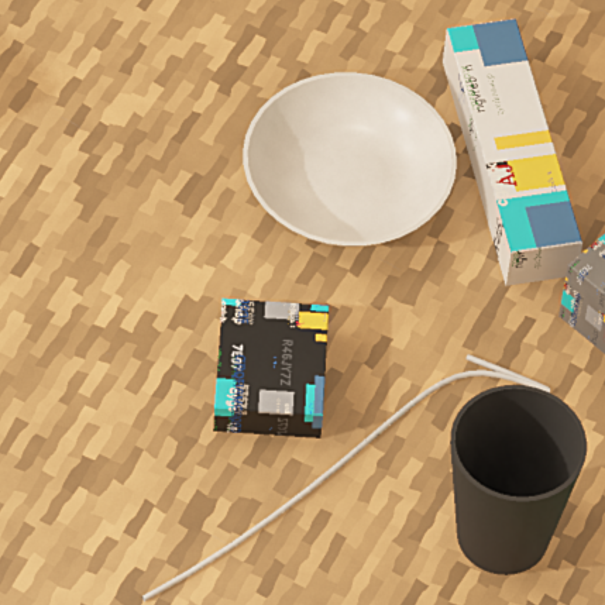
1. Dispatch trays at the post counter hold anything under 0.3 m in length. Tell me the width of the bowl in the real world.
0.14 m
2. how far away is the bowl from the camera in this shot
2.74 m
